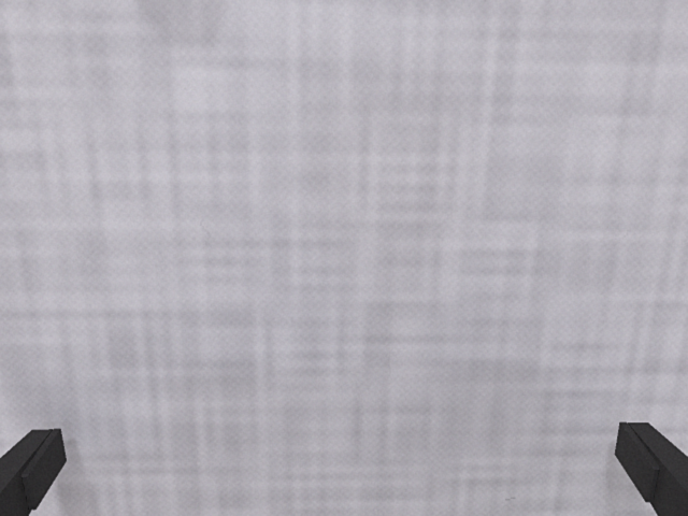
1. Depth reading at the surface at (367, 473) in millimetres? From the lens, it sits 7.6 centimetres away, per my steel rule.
76 mm
